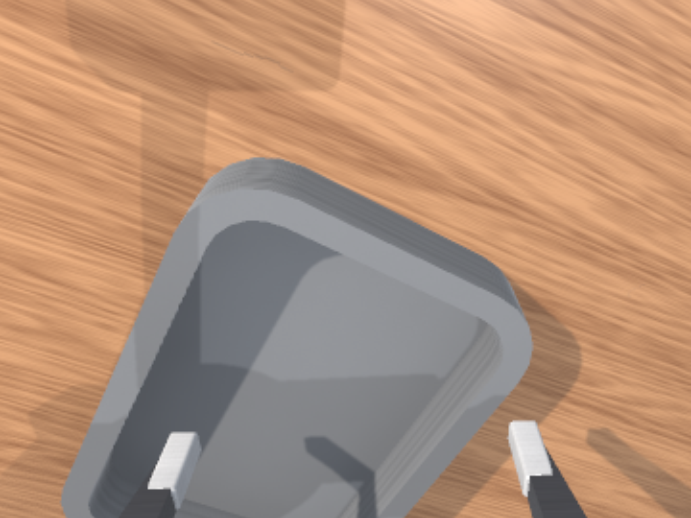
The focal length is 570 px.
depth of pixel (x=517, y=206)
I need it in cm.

Seen from the camera, pixel (x=517, y=206) lies at a depth of 15.4 cm.

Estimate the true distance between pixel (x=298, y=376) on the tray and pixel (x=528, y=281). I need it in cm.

The distance from pixel (x=298, y=376) on the tray to pixel (x=528, y=281) is 7.7 cm.

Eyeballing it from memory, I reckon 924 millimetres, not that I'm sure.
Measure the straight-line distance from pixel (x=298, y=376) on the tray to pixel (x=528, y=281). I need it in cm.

From pixel (x=298, y=376) on the tray to pixel (x=528, y=281) it is 7.7 cm.

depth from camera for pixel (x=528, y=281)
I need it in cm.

In camera coordinates, pixel (x=528, y=281) has a depth of 16.6 cm.

